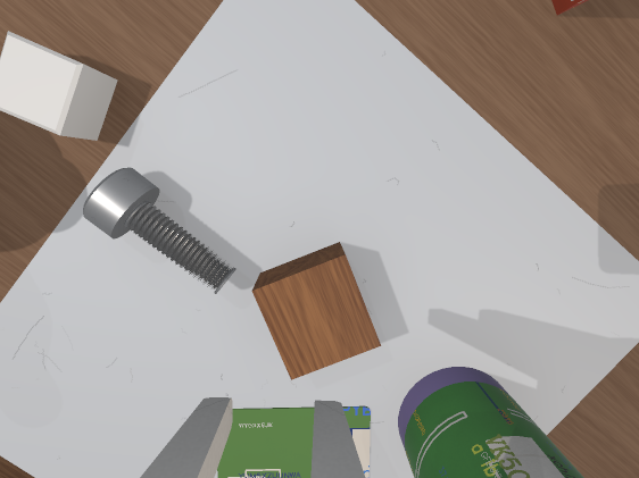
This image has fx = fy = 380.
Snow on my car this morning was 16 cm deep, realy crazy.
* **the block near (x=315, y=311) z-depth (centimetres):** 17
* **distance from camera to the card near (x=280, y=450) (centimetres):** 21
